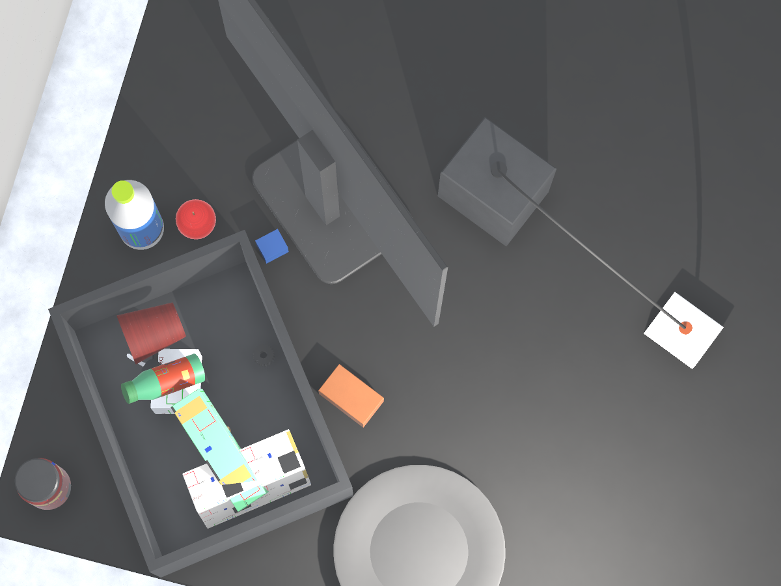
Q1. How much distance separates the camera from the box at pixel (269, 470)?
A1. 2.33 m

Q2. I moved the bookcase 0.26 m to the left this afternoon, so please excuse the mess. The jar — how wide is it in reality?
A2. 0.06 m

